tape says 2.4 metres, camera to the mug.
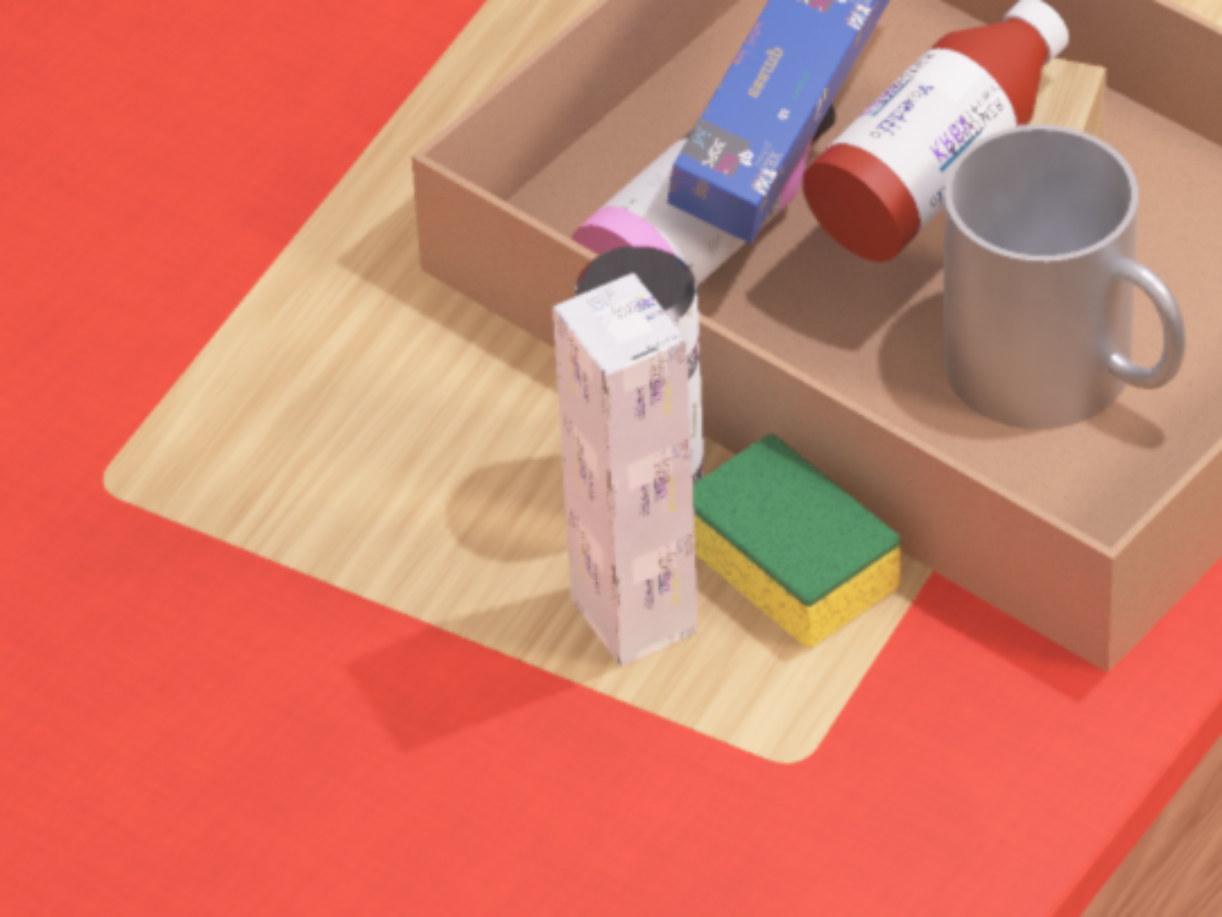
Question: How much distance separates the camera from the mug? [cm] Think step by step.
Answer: Distance from the camera ≈ 240.0 cm, as given
No estimate is needed, so the answer is 240.0 cm.
